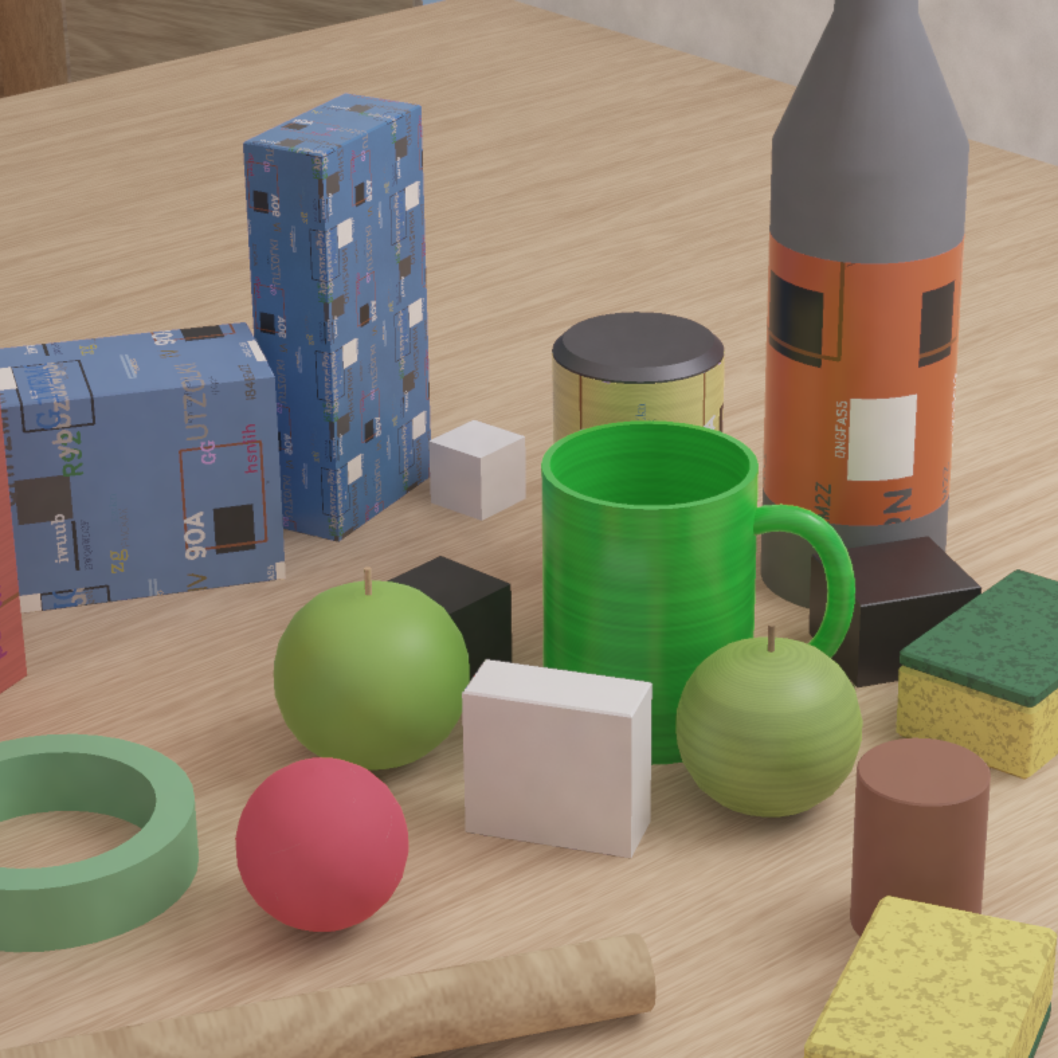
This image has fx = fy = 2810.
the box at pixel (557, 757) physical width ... 2.6 inches
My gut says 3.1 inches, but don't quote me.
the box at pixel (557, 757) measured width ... 2.6 inches
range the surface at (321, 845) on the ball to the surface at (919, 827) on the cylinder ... 7.5 inches
